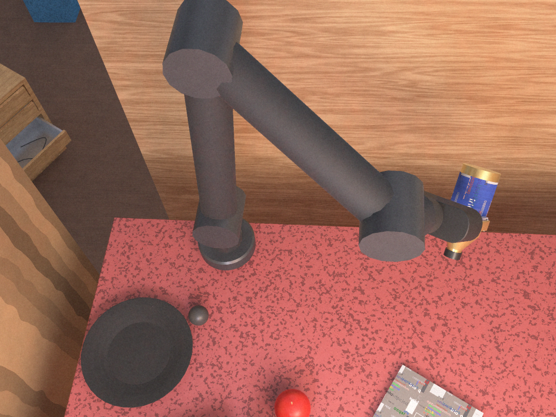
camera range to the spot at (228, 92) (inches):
30.5
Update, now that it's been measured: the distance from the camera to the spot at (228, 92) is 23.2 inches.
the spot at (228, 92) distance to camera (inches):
23.2
